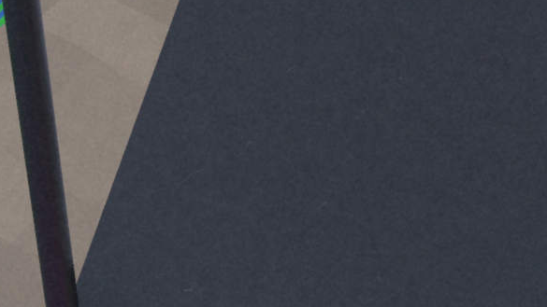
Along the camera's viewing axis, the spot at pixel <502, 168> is 114.7 centimeters out.
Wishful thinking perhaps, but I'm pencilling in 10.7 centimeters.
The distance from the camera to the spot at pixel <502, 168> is 114.7 centimeters.
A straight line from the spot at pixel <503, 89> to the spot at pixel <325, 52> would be 7.7 centimeters long.
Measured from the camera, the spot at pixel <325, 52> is 118.9 centimeters away.
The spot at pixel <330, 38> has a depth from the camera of 119.3 centimeters.
